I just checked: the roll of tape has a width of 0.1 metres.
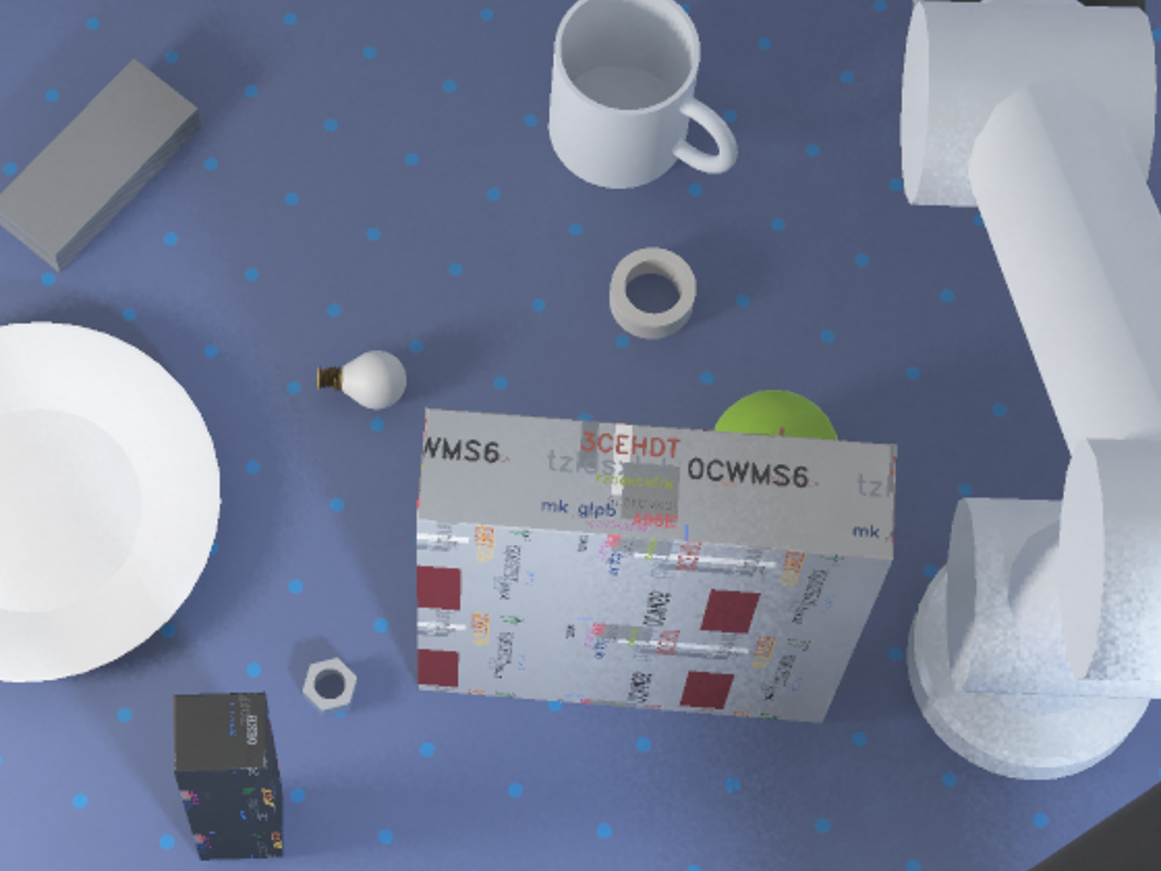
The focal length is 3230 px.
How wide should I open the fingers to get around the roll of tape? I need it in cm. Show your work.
True size = 10.0 cm (given)
So the width is 10.0 cm.
